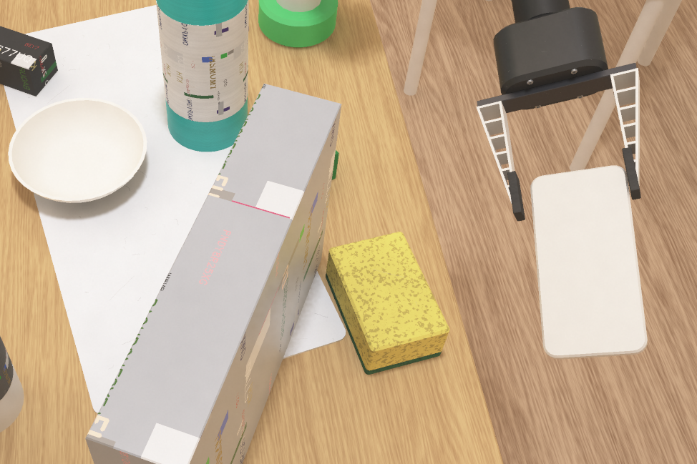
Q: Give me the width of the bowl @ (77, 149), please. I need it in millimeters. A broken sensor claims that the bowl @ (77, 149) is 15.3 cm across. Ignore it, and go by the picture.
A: 122 millimeters
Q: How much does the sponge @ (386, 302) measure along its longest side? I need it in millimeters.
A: 105 millimeters
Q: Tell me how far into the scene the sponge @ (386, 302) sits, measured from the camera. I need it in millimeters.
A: 687 millimeters
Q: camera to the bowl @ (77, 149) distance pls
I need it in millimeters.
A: 820 millimeters
